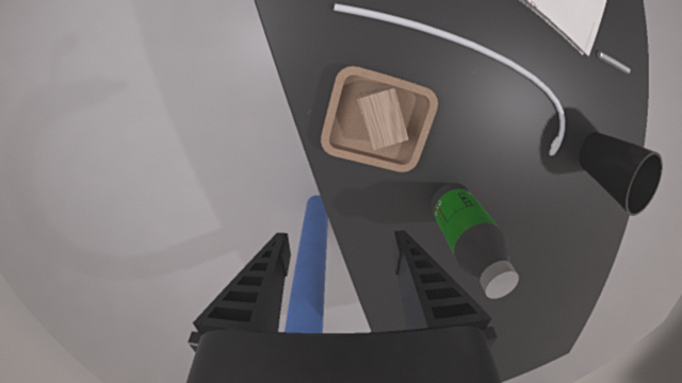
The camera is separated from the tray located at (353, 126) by 27 centimetres.
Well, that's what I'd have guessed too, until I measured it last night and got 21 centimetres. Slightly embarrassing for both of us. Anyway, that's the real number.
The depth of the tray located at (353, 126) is 21 centimetres.
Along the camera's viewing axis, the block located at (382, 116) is 18 centimetres out.
